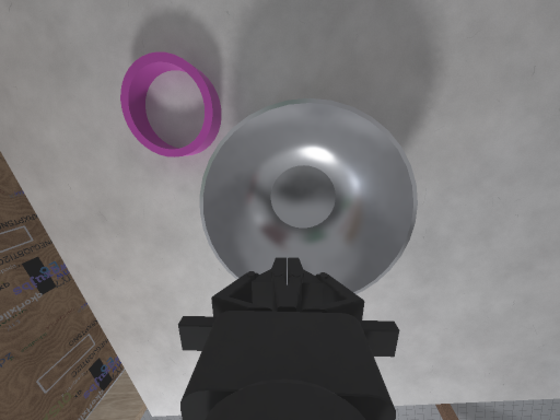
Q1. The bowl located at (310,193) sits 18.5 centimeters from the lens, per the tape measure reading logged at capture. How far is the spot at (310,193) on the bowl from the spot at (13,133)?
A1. 27.6 centimeters

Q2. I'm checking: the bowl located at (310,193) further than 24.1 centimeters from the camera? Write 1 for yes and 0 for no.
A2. 0

